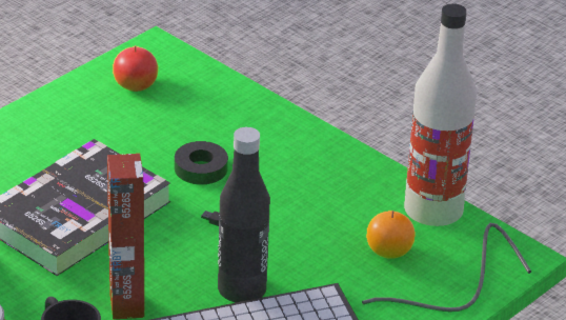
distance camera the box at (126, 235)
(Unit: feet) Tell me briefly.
Maybe 7.7 ft.
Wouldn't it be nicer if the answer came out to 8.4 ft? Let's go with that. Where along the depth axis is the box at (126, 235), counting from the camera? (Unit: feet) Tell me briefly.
Close to 7.7 ft.
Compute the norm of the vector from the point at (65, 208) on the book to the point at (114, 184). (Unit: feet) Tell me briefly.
Estimated: 0.8 ft.
